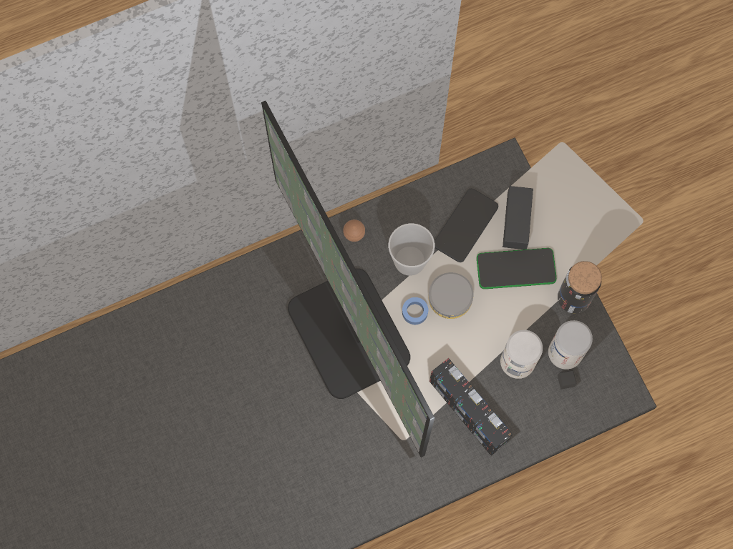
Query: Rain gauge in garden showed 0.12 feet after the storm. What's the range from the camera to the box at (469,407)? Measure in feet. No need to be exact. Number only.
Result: 8
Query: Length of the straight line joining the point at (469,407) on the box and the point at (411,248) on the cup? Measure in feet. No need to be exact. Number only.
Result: 1
